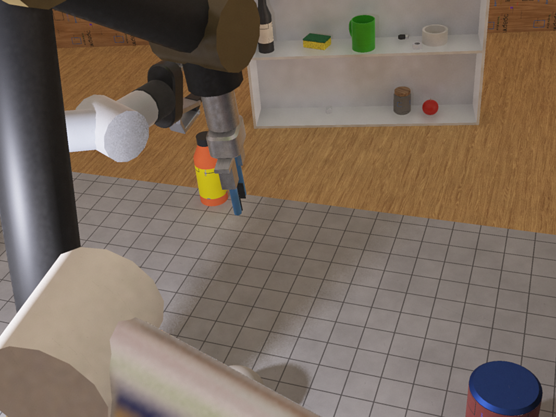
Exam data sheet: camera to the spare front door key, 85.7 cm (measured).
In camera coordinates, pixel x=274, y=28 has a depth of 290.2 cm.
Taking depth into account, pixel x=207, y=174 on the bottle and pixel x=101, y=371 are 80.9 cm apart.
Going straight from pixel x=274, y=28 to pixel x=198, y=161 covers 177 cm.
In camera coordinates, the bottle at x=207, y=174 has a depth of 125.6 cm.
